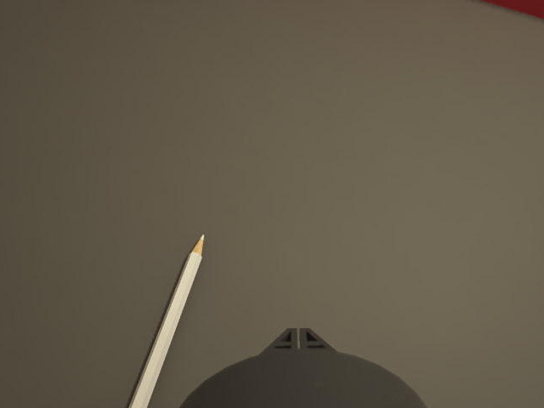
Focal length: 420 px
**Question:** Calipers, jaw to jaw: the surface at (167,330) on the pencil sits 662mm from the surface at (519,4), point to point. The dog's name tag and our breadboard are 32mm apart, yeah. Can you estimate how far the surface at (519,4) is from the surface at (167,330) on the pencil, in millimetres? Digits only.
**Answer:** 662

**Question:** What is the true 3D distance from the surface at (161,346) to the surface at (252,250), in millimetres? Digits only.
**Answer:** 87

